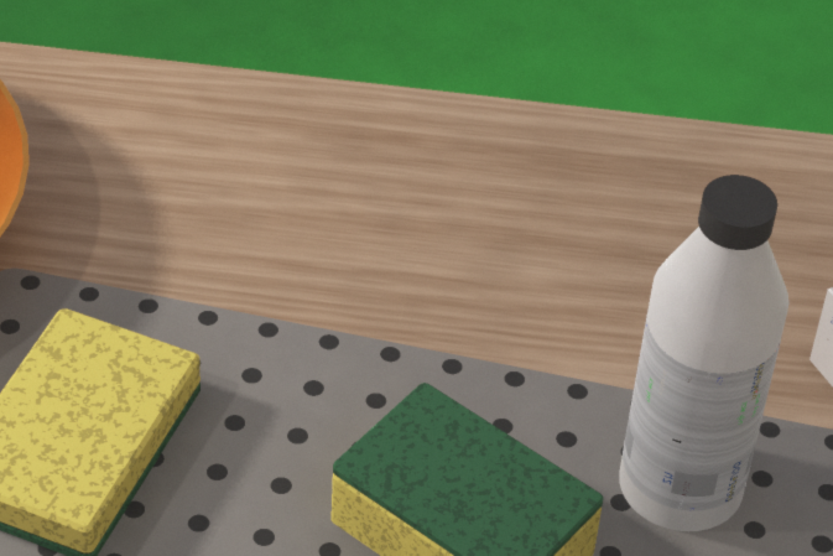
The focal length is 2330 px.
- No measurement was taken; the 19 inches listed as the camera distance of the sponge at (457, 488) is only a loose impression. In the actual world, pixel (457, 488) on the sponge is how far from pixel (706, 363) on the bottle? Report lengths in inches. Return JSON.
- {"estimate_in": 4.8}
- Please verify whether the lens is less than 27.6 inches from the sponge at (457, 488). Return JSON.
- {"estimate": false}
